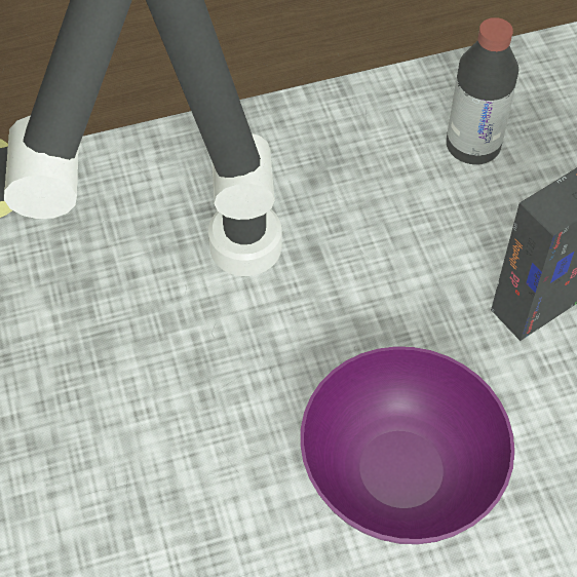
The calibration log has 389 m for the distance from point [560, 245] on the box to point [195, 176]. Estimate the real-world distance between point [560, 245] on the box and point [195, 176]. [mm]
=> That 389 m doesn't fit this picture. I'd estimate 389 mm.
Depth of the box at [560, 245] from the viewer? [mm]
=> about 994 mm
